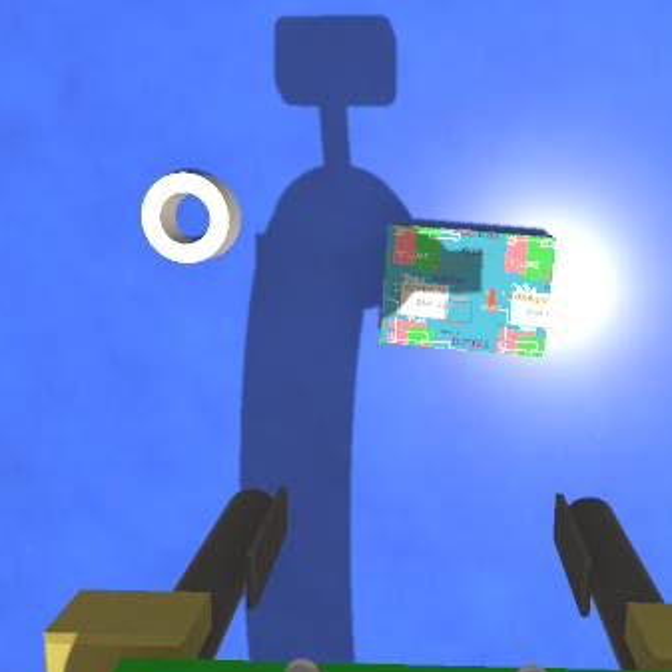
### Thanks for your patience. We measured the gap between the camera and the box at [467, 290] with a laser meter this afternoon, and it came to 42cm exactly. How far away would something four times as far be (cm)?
168cm.

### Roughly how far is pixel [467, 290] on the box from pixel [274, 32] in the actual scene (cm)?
About 25.5cm.

